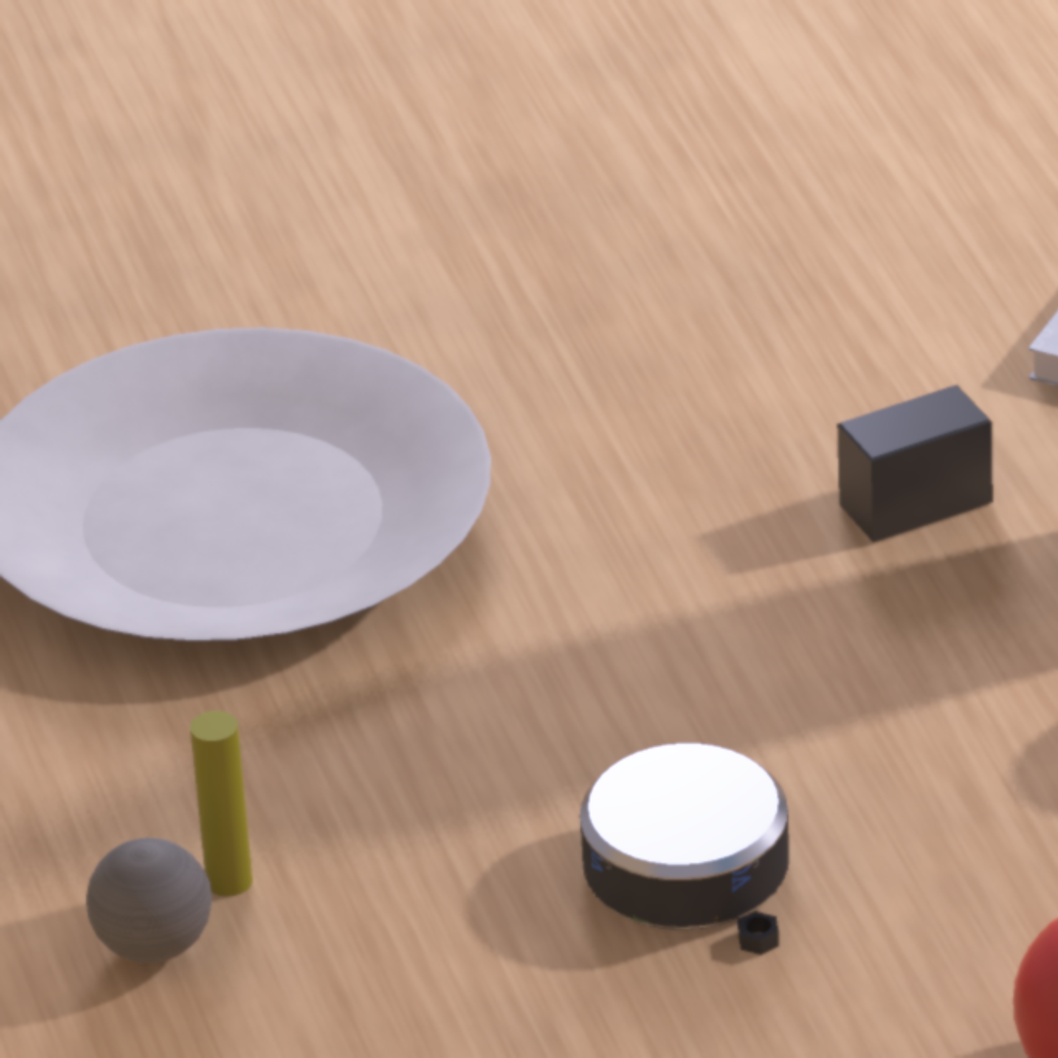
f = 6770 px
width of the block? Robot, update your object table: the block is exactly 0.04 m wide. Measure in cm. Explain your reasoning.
Actual span ≈ 4.0 cm (your figure)
There's nothing to calculate: the width is 4.0 cm.
